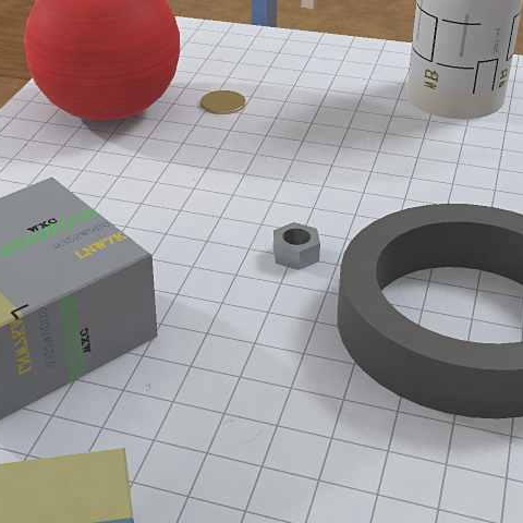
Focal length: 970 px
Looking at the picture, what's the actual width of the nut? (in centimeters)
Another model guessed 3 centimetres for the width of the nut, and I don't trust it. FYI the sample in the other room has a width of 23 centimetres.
2 cm.

